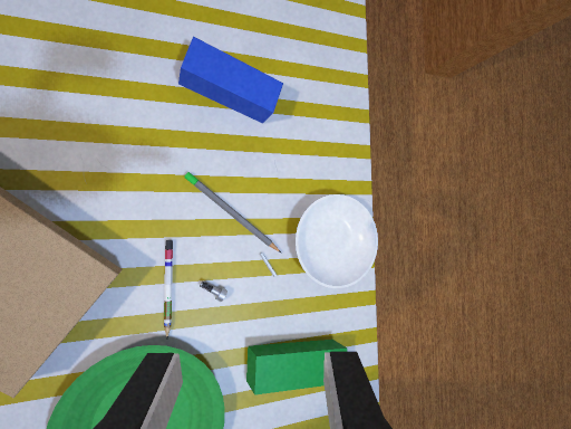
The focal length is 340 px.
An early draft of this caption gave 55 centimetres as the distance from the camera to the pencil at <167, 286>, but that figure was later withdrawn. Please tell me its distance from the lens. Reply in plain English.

Close to 37.3 centimetres.

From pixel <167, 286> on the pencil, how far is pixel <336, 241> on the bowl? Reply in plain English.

About 21.9 centimetres apart.

